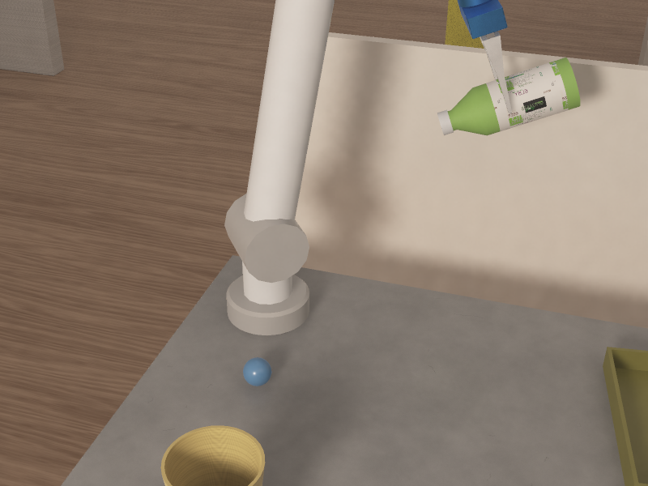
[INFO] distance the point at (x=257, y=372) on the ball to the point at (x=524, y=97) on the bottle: 460 mm.
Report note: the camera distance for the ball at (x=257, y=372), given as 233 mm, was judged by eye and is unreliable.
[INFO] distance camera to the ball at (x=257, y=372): 982 mm.
